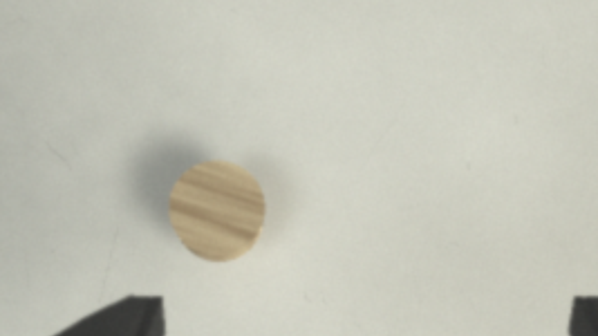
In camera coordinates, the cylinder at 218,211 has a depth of 10.1 inches.
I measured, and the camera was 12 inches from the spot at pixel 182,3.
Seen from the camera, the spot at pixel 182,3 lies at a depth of 12 inches.
